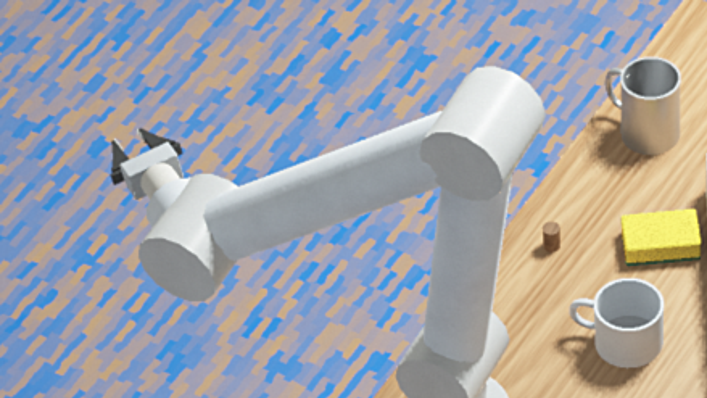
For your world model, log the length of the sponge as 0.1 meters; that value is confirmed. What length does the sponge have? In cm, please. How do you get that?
Physical size = 10.0 cm (your figure)
Answer: 10.0 cm
